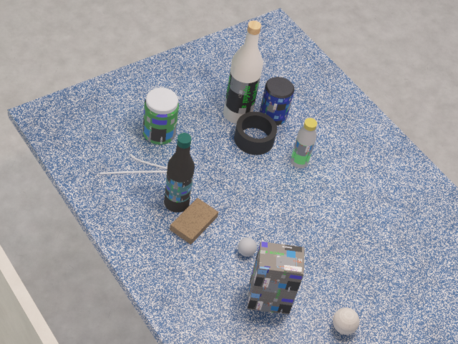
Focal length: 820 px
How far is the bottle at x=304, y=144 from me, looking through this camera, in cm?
195 cm
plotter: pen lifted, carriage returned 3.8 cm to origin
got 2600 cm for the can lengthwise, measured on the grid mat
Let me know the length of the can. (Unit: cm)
Roughly 10 cm. The 2600 cm figure must have the wrong number or unit.
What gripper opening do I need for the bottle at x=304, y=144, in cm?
4 cm
